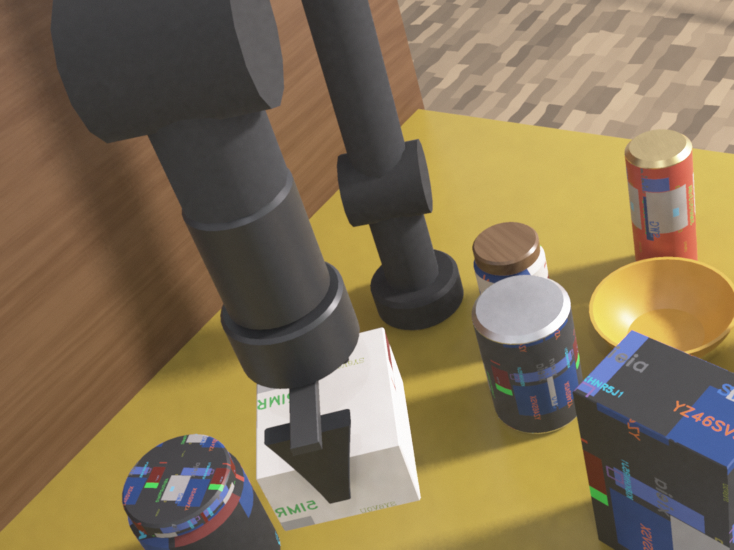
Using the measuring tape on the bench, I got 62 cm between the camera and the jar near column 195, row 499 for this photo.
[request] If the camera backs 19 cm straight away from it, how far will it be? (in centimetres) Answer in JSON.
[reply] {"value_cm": 81}
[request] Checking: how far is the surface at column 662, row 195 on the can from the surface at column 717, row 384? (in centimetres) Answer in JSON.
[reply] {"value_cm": 25.1}
